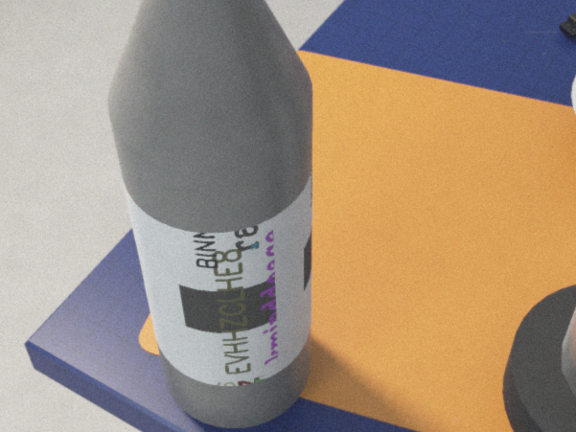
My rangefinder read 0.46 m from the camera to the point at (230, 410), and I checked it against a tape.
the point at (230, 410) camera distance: 0.46 m
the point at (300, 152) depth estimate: 0.36 m
